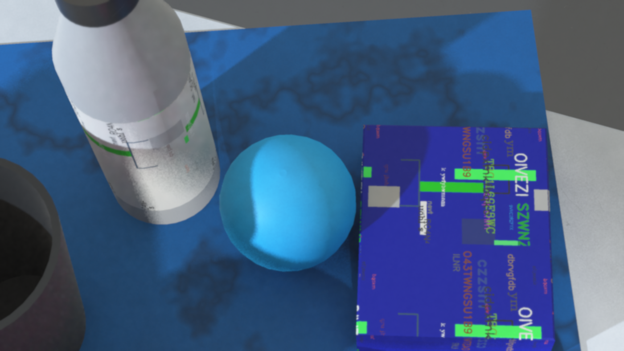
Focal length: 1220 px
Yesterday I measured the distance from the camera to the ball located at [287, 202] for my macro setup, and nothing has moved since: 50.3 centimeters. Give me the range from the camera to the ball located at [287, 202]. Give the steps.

Distance ≈ 50.3 cm (your figure)
There's nothing to calculate: the depth is 50.3 cm.
